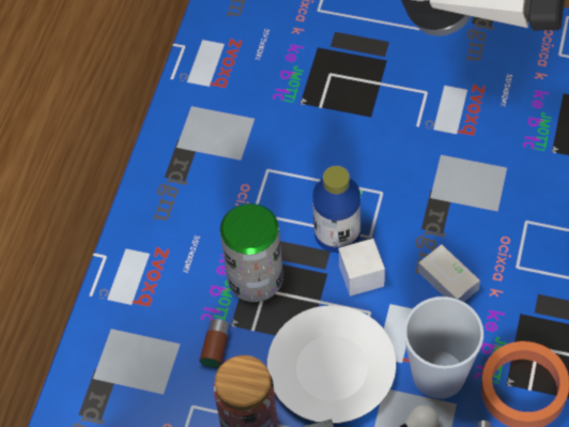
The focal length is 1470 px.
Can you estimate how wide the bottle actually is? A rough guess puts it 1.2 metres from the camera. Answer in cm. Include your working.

Distance from the camera ≈ 169.6 cm
Edge pixels: (313, 209), (359, 209)
Size in pixels = 359 − 313 = 46 px
Physical size = distance from the camera × size in pixels / focal length = 169.6 × 46 / 1470 = 5.3 cm
